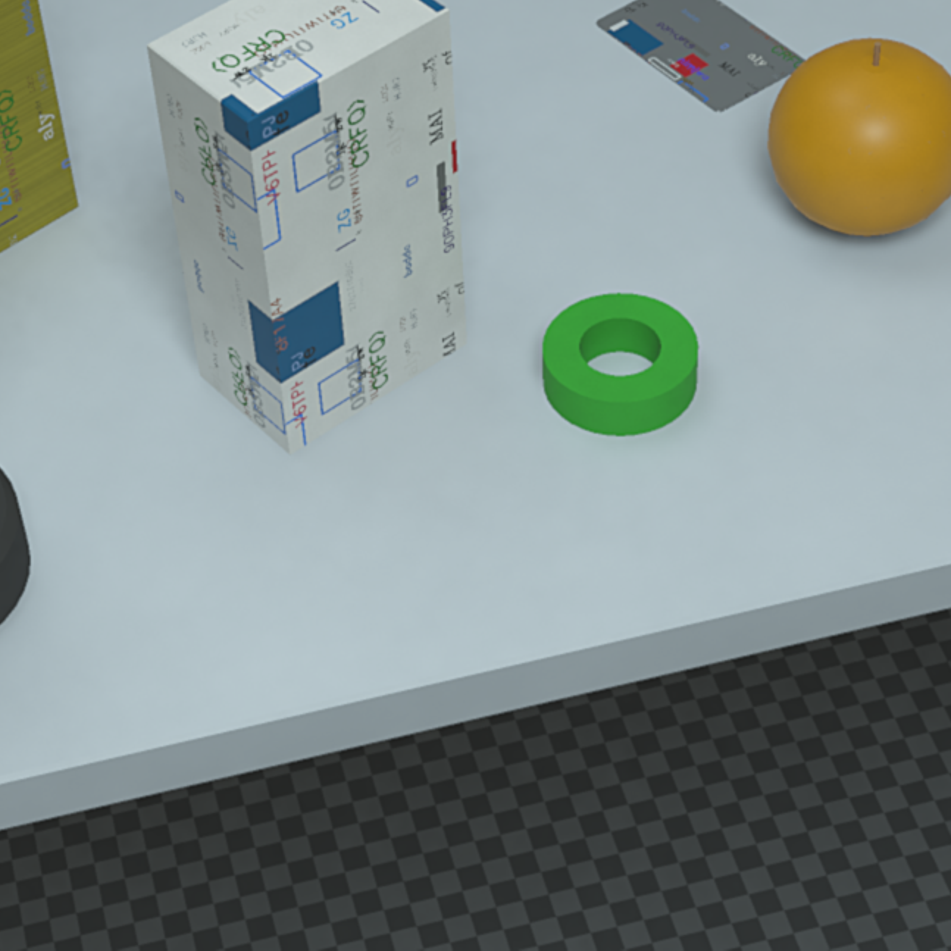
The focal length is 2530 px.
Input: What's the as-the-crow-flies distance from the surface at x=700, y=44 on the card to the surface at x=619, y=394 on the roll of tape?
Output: 0.242 m
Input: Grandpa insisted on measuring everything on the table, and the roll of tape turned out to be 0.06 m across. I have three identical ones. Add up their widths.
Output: 0.18 m
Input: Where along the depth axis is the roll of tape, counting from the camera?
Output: 0.978 m
